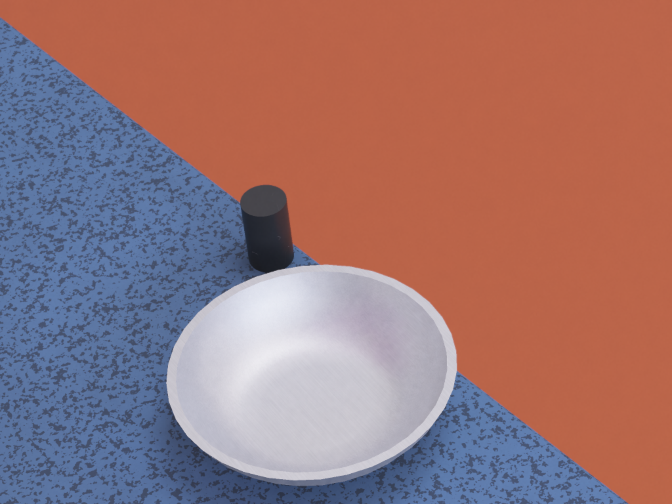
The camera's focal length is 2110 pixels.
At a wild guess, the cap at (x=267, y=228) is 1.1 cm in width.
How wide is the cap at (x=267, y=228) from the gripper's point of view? The width of the cap at (x=267, y=228) is 1.5 cm.
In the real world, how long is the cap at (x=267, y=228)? The overall length of the cap at (x=267, y=228) works out to 3 cm.
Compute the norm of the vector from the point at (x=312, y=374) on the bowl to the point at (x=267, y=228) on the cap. Between the point at (x=312, y=374) on the bowl and the point at (x=267, y=228) on the cap, the distance is 5.6 cm.
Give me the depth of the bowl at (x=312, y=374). The bowl at (x=312, y=374) sits 68.6 cm from the camera.
